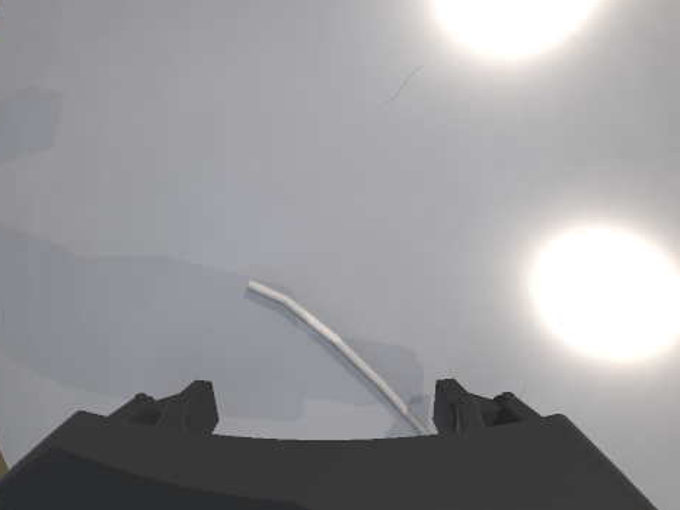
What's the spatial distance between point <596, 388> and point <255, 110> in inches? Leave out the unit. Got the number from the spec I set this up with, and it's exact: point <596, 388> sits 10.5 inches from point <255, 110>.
10.5

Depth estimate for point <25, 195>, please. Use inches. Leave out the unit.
6.9

